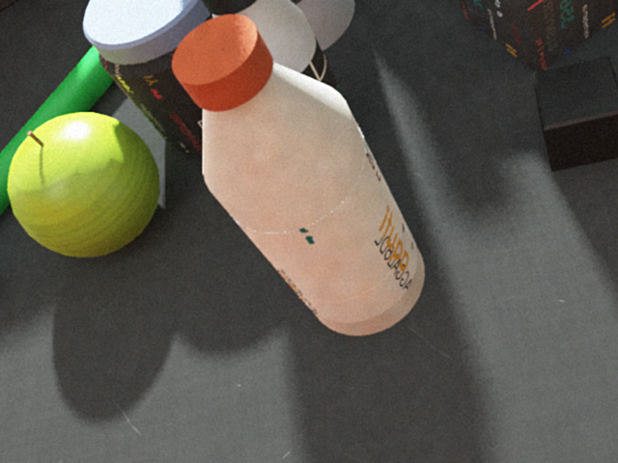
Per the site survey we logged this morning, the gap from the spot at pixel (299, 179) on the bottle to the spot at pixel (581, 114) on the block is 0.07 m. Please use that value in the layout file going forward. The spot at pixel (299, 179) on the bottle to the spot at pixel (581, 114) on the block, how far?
No need to estimate: it's 0.07 m.
